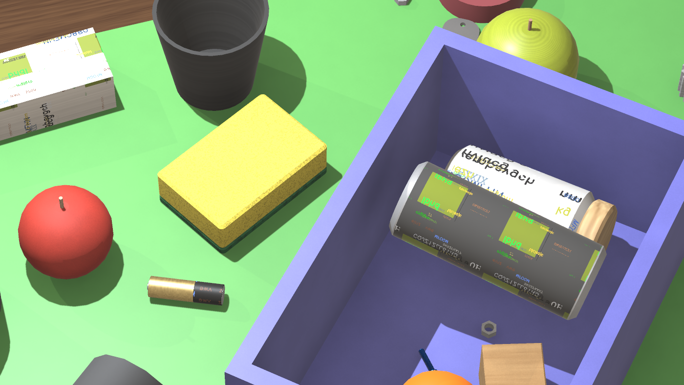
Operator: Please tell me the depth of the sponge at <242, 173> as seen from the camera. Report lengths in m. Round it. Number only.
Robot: 1.6
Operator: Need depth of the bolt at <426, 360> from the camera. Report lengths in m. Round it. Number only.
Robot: 1.5
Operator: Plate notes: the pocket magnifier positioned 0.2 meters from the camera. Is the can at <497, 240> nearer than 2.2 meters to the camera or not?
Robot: Yep.
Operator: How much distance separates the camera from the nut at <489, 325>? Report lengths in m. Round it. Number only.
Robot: 1.5
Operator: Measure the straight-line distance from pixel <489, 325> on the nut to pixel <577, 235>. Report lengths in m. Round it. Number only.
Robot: 0.1
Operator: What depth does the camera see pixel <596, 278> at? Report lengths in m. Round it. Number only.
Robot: 1.6
